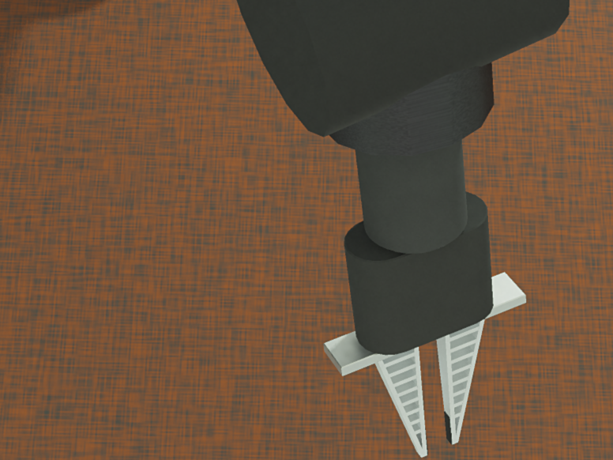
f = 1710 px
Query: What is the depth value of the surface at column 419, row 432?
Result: The distance between the lens and the surface at column 419, row 432 is 36 inches.
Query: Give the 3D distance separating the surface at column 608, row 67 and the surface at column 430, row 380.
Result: Taking depth into account, the surface at column 608, row 67 and the surface at column 430, row 380 are 10 inches apart.
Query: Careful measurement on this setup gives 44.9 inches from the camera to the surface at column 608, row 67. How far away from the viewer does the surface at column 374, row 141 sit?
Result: Seen from the camera, the surface at column 374, row 141 lies at a depth of 29.8 inches.
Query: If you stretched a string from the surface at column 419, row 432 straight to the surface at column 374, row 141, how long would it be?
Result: The vector from the surface at column 419, row 432 to the surface at column 374, row 141 has a length of 8.6 inches.
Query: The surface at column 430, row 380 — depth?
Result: The camera depth at the surface at column 430, row 380 is 41.3 inches.
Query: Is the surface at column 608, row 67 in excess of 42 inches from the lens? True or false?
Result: true
